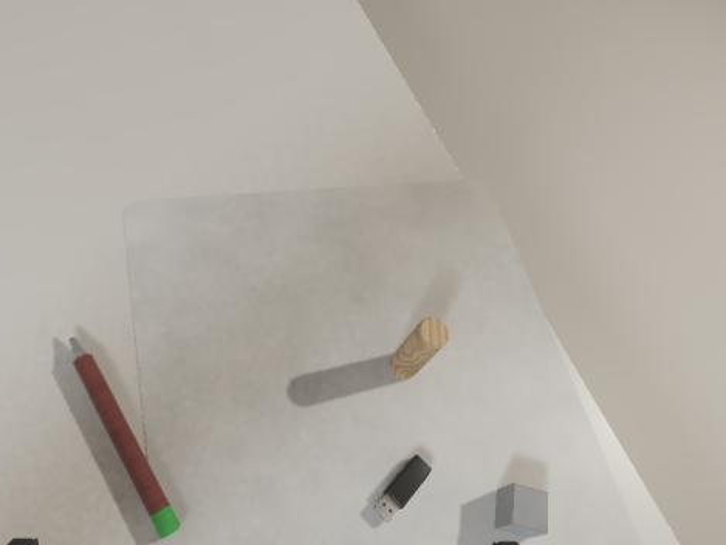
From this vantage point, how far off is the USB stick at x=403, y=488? About 15.4 inches.
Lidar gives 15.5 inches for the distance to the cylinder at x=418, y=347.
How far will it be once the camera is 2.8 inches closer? 12.7 inches.
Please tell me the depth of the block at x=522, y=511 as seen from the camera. About 15.4 inches.
